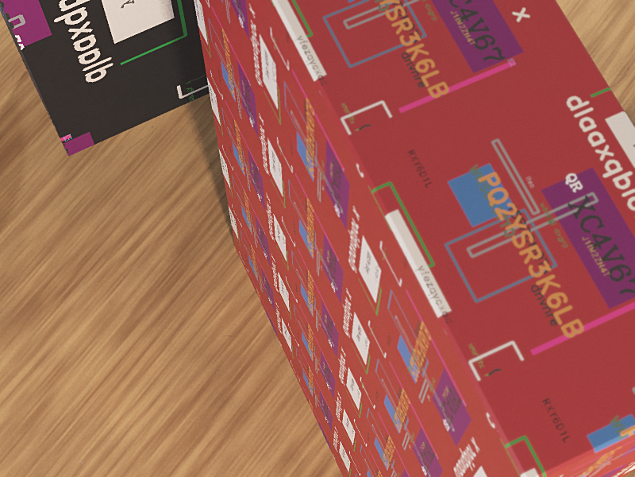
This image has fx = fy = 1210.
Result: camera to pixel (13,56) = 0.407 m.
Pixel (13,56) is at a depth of 0.407 m.
